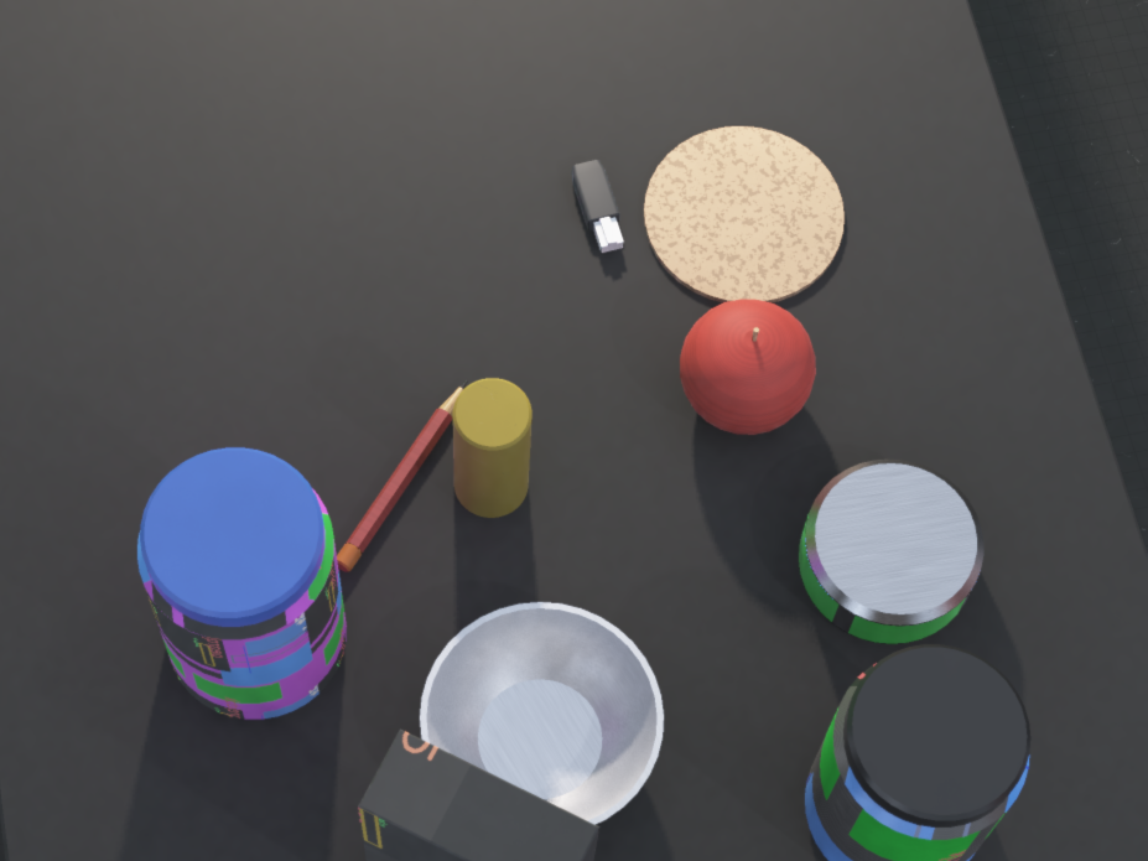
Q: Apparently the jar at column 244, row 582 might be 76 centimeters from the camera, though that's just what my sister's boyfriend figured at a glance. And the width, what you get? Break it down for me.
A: Depth ~ 105.8 cm
Endpoints: (154, 613), (334, 553)
Size in pixels = sqrt((334 - 154)**2 + (613 - 553)**2) = 190 px
Focal length ~ 2450 px
Real size = depth * size in pixels / focal length = 105.8 * 190 / 2450 = 8.2 cm
